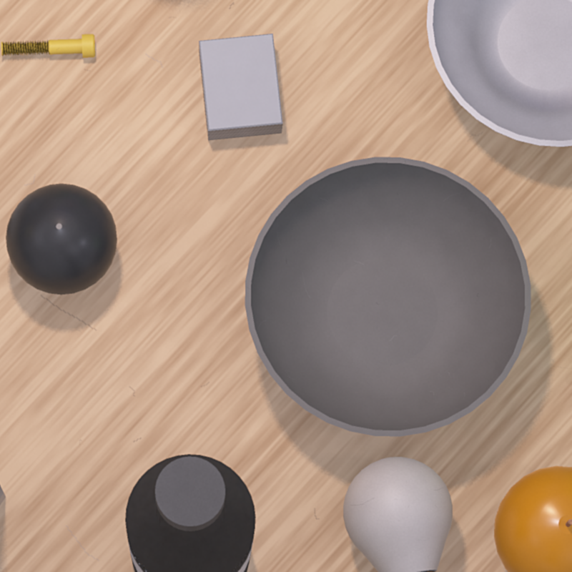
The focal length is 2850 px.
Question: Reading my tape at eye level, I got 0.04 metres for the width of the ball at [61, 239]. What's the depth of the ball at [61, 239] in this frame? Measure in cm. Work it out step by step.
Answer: Actual size ≈ 4.0 cm (given)
Opposite edges: (9, 256), (114, 221)
Apparent size = √((114 − 9)² + (256 − 221)²) = 111 px
Distance from the camera = focal length × actual size / apparent size = 2850 × 4.0 / 111 = 102.7 cm
